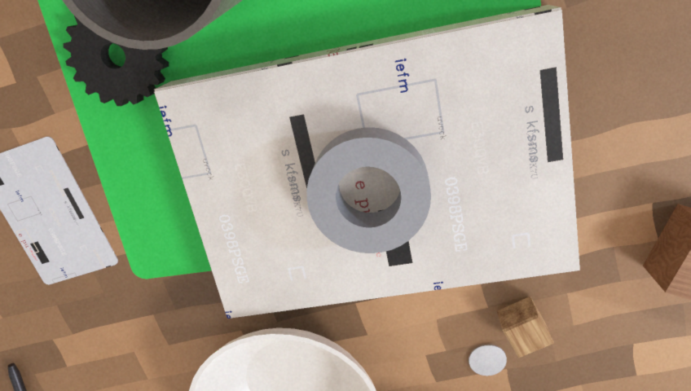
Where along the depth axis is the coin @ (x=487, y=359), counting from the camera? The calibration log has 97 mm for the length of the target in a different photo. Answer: The z-distance from the camera to the coin @ (x=487, y=359) is 356 mm.
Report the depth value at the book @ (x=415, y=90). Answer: The book @ (x=415, y=90) has a depth from the camera of 276 mm.
